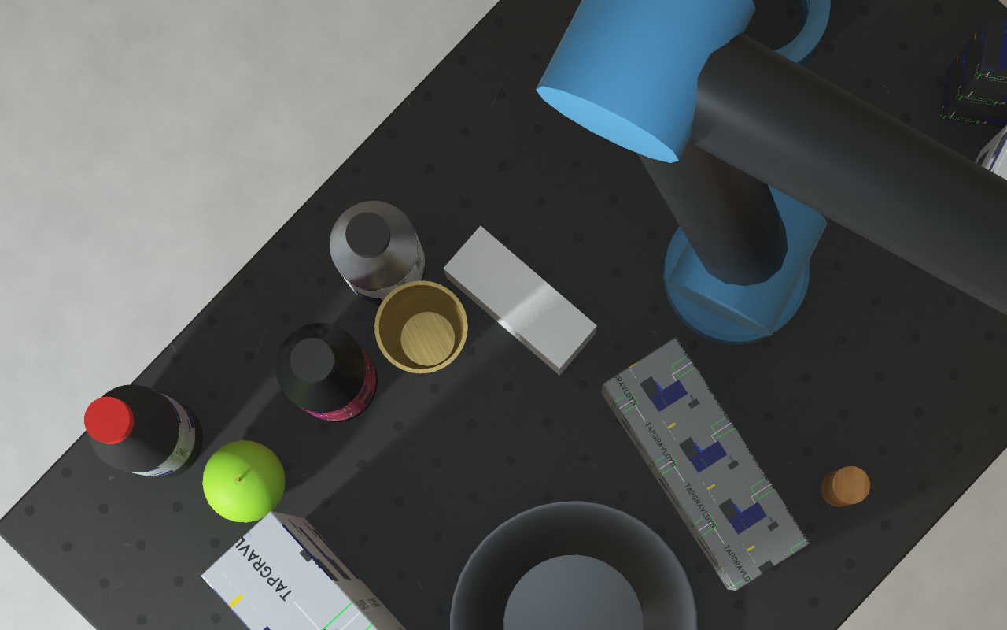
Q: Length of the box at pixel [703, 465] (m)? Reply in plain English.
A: It's about 0.17 metres long.
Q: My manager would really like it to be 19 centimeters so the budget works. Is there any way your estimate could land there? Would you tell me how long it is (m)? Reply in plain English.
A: About 0.17 metres, I think.
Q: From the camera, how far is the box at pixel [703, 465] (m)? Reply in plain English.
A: Looks like 1.74 metres.
